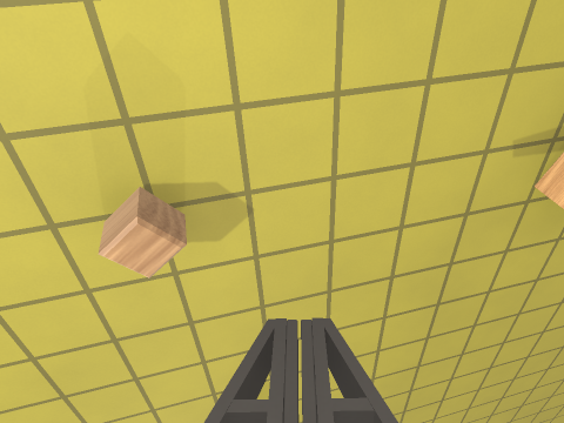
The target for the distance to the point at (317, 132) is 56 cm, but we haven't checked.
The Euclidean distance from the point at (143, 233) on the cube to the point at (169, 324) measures 7.6 cm.
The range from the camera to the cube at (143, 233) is 12.8 cm.
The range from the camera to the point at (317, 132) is 14.3 cm.
